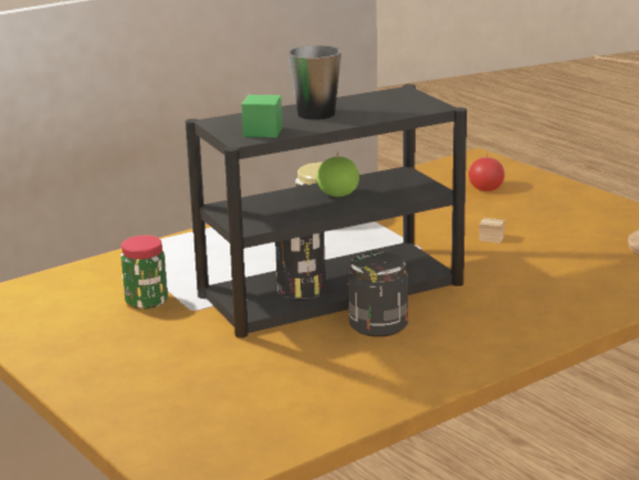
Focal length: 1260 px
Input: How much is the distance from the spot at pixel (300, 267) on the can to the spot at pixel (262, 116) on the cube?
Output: 0.8 feet.
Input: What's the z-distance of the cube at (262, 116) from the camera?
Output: 5.7 feet.
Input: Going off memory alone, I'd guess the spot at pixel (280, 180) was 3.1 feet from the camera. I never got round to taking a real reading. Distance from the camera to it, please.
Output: 8.9 feet.
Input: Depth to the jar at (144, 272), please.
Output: 6.1 feet.
